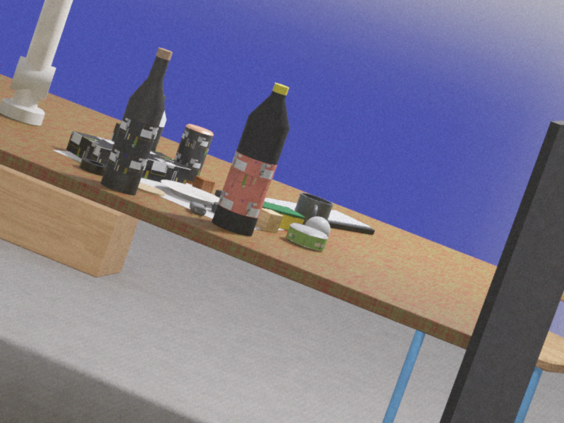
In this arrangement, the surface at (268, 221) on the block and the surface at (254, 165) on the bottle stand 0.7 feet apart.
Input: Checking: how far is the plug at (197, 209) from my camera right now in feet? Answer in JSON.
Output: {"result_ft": 14.4}
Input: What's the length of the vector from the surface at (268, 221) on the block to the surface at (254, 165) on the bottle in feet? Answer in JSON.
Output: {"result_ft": 0.7}
